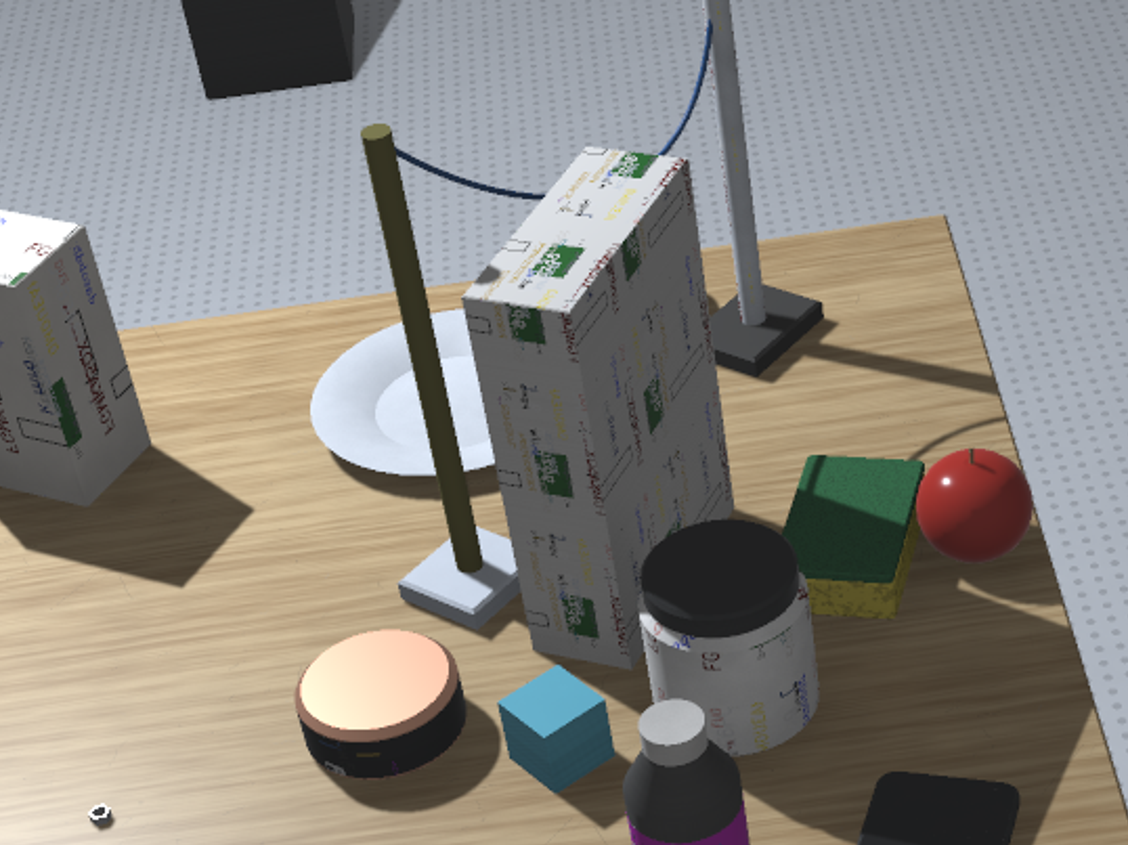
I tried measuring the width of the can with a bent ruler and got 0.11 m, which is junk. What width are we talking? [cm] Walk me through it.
Depth ≈ 134.0 cm
Opposite edges: (300, 725), (461, 685)
Apparent span = √((461 - 300)² + (725 - 685)²) = 166 px
Focal length ≈ 2630 px
True span = depth · apparent span / focal length = 134.0 · 166 / 2630 = 8.5 cm
